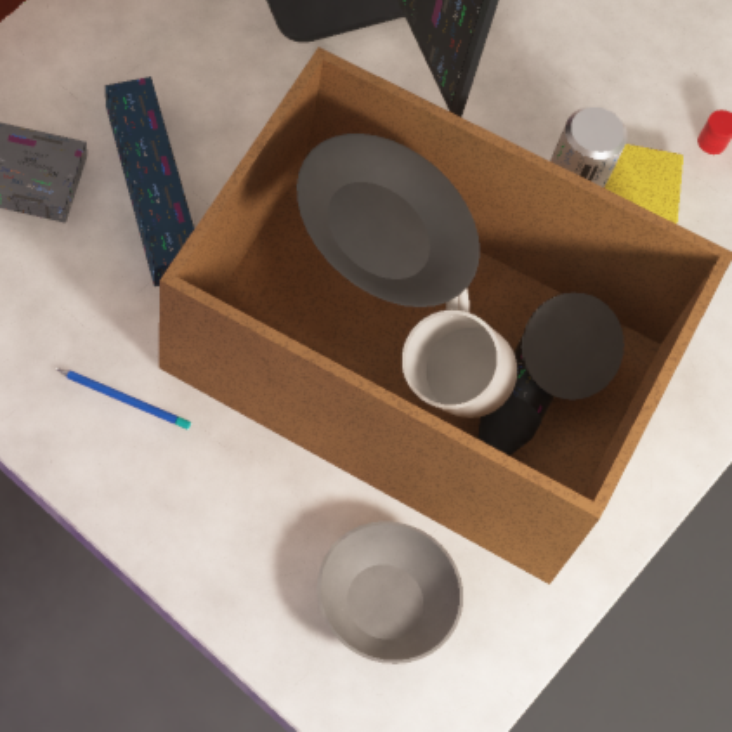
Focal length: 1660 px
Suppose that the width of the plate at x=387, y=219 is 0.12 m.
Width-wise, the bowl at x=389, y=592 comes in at 0.08 m.
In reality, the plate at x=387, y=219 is 0.12 m wide.
